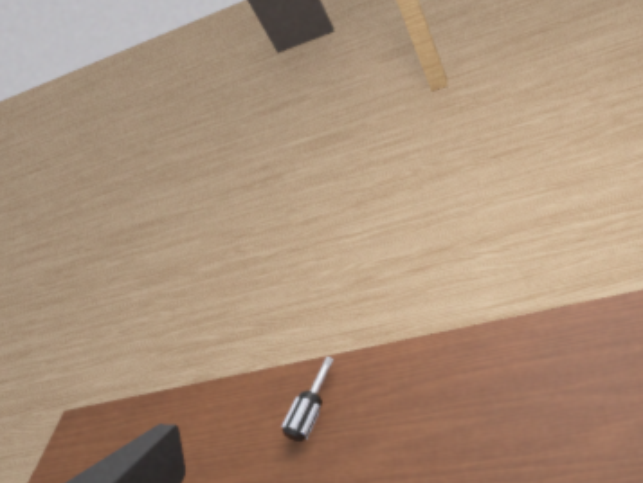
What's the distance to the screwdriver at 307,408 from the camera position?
Looks like 0.547 meters.
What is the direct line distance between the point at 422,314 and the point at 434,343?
Estimated: 0.944 meters.
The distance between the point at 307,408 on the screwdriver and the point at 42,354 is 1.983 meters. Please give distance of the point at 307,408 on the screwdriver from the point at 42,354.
1.983 meters
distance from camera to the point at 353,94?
2.607 meters.
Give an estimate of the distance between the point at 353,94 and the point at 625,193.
Straight line: 1.464 meters.
